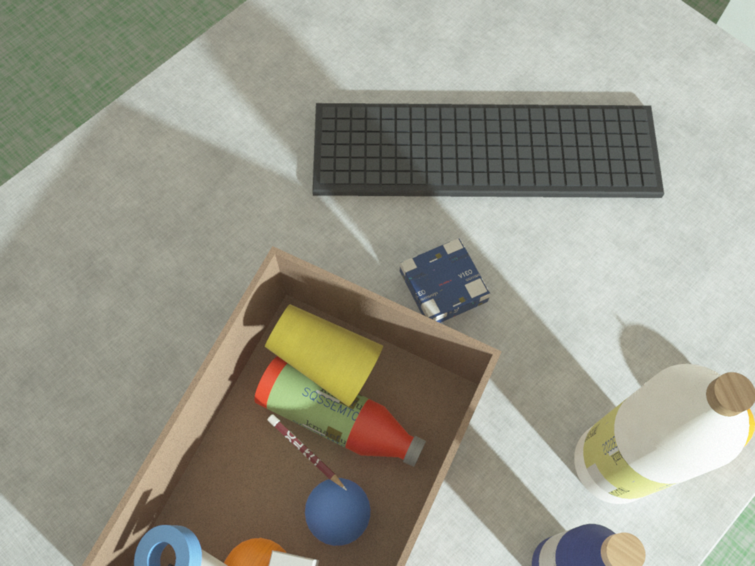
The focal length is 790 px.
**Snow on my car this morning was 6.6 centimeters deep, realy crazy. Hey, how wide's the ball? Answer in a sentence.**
Width-wise, the ball comes in at 6.5 centimeters.

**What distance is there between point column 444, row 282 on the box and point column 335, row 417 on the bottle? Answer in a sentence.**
As the crow flies, point column 444, row 282 on the box to point column 335, row 417 on the bottle is 20.7 centimeters.

